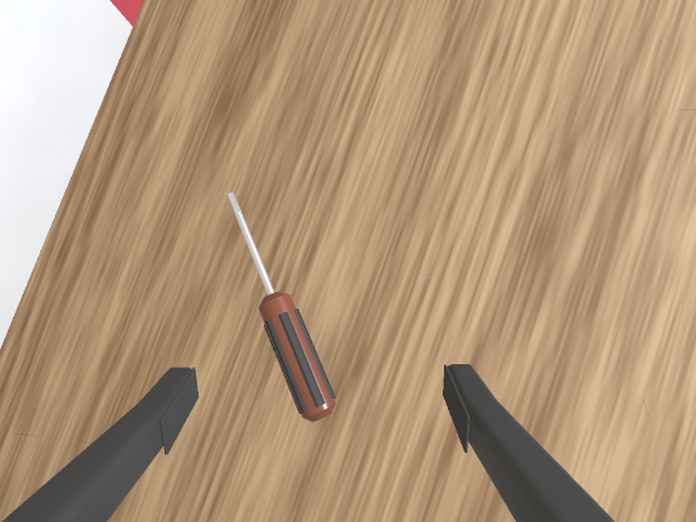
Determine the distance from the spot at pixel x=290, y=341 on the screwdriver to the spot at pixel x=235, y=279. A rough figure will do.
4 centimetres.
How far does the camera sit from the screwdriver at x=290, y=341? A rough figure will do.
19 centimetres.
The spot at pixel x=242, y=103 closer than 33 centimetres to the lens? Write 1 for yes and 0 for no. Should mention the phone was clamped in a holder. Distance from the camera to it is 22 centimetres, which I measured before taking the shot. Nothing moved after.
1.
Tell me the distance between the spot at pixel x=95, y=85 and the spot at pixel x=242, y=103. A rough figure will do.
31 centimetres.
